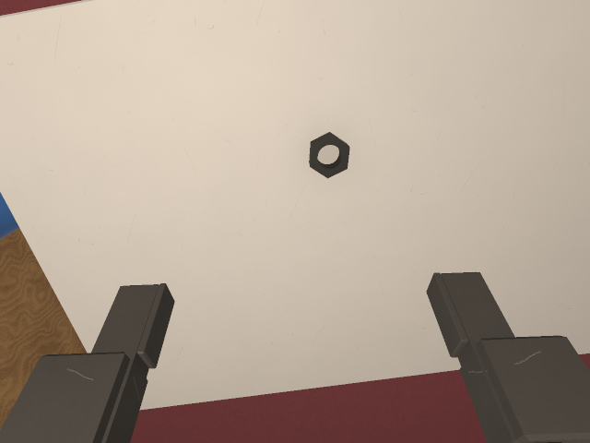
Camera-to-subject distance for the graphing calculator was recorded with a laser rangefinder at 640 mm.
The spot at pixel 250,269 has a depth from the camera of 407 mm.
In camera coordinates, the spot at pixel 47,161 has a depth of 350 mm.
